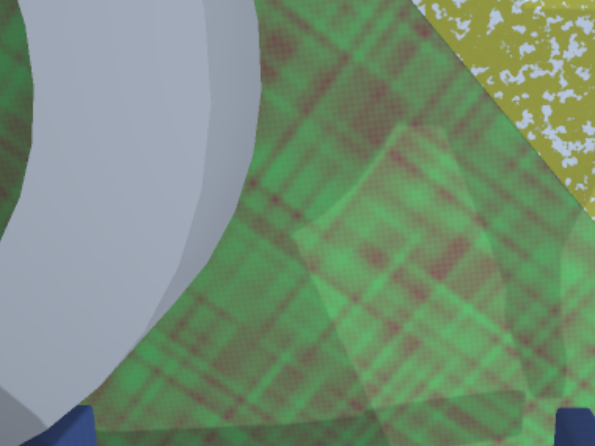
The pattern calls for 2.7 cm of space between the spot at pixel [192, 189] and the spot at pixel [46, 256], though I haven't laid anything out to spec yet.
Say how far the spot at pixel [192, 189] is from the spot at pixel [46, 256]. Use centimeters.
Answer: Approx. 2 cm
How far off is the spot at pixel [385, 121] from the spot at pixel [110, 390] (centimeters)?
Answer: Approx. 6.7 cm
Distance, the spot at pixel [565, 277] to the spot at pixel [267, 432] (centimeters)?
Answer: Approx. 5.9 cm
